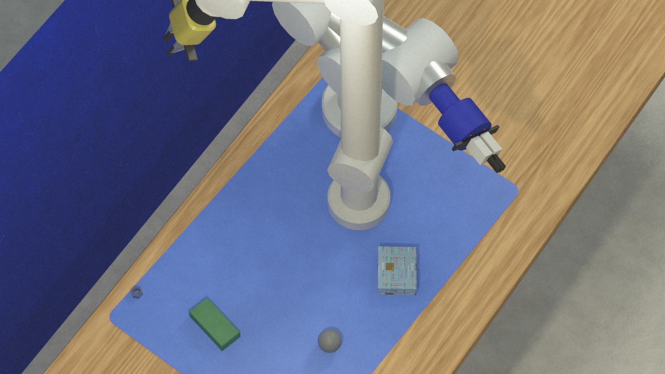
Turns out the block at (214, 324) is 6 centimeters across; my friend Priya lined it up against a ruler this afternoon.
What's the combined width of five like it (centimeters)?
30 centimeters
